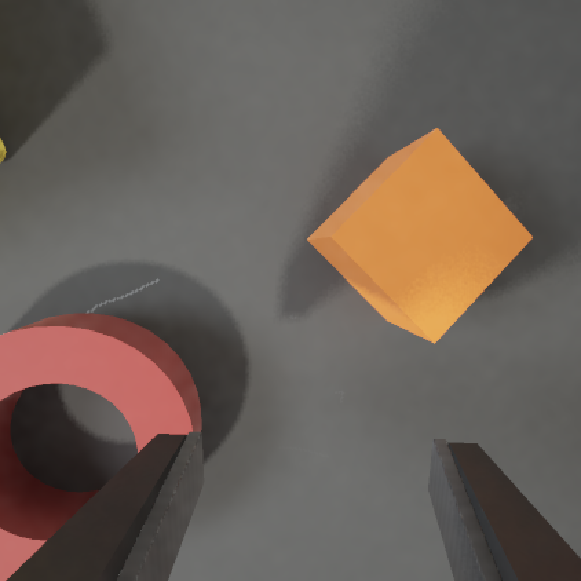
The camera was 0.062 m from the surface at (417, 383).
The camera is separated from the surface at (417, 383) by 0.062 m.
